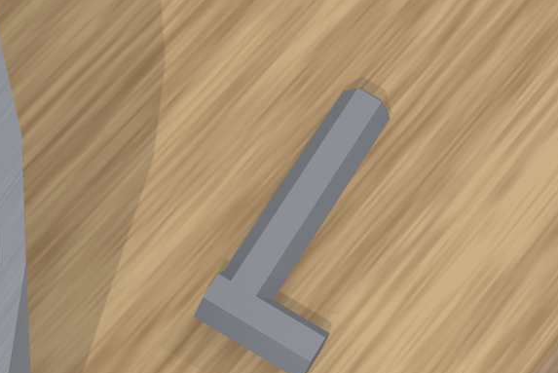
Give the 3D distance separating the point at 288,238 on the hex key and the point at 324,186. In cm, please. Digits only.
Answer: 1.1
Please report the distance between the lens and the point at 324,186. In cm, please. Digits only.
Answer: 29.5
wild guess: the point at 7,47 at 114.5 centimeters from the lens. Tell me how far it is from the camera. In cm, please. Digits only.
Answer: 30.8
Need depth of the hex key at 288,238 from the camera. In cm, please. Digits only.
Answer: 29.1
